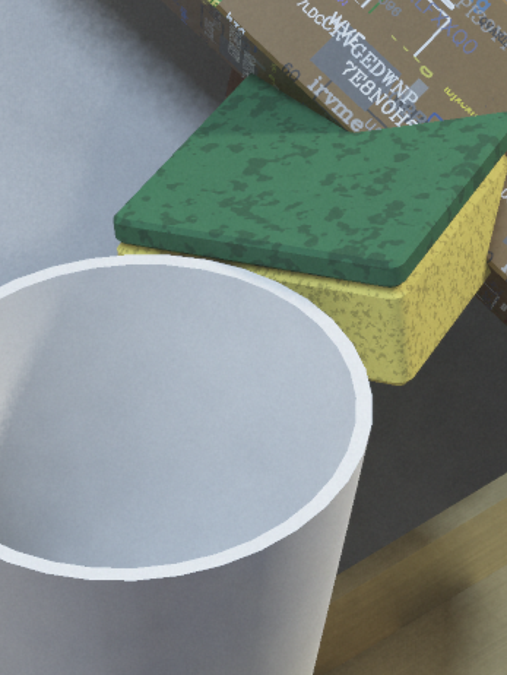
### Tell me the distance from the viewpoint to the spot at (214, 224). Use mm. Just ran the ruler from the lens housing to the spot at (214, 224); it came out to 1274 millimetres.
1274 millimetres.

